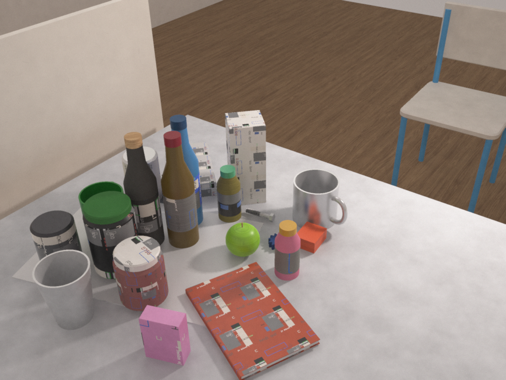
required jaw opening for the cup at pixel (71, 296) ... 3 inches
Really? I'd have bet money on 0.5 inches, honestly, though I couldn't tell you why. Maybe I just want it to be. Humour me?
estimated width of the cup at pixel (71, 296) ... 3 inches
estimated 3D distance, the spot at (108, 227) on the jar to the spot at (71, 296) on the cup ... 5.1 inches
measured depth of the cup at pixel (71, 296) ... 33.2 inches
